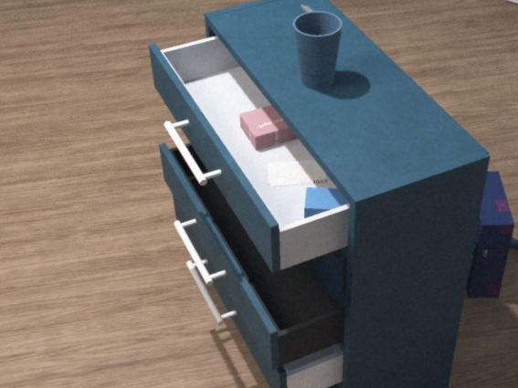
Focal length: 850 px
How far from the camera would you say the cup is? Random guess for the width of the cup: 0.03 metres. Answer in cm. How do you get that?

Physical size ≈ 5.8 cm
Edges: (297, 50), (337, 50)
Apparent size = 337 - 297 = 40 px
Depth = focal length * physical size / apparent size = 850 * 5.8 / 40 = 123.2 cm
